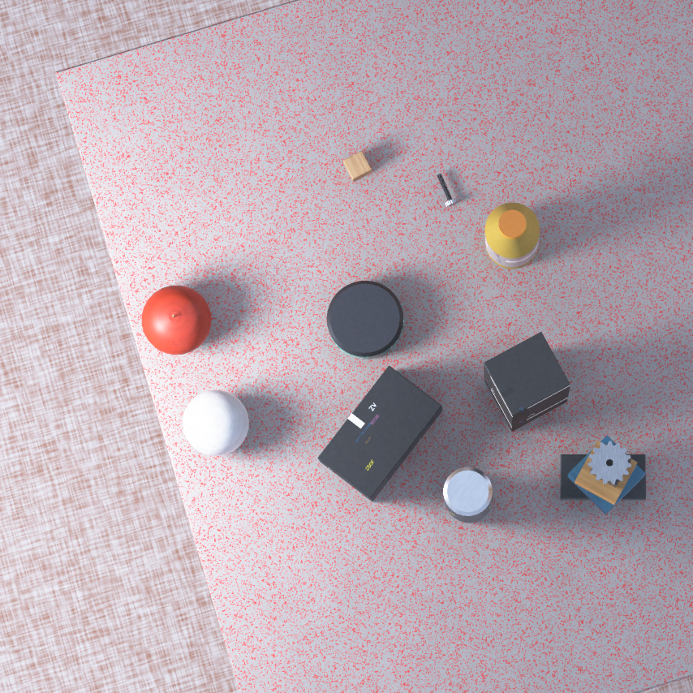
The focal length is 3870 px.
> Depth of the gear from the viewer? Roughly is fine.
approx. 14 feet
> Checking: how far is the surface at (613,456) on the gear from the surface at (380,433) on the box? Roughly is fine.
approx. 1 foot
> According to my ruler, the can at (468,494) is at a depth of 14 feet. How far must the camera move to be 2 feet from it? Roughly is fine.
12 feet
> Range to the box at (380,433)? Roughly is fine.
approx. 14 feet
